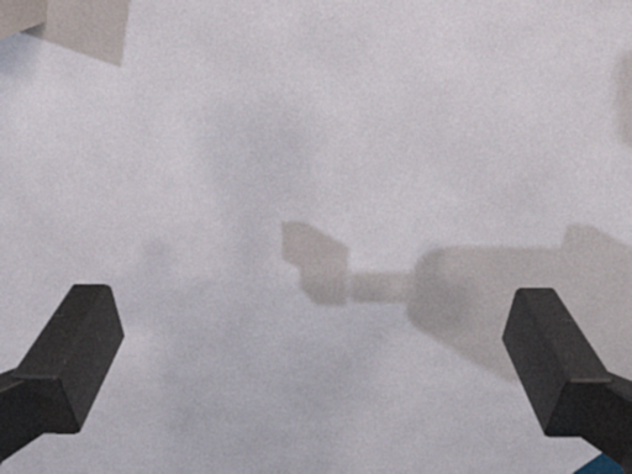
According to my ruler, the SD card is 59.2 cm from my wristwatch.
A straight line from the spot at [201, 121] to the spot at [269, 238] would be 5.8 cm long.
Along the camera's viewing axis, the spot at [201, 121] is 18.5 cm out.
